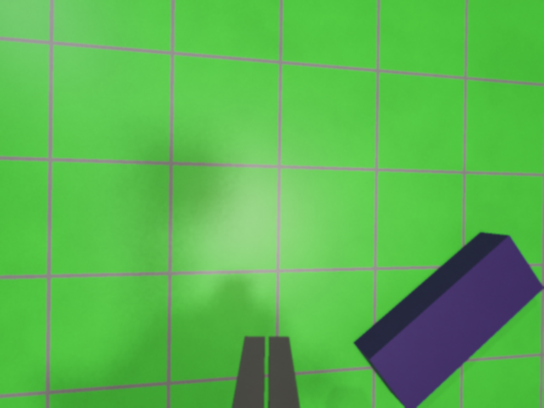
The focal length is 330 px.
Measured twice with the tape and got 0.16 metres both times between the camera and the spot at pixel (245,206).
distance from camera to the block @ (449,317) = 0.158 metres.
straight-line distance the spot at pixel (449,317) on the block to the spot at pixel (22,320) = 0.194 metres.
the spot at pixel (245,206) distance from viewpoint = 0.16 metres.
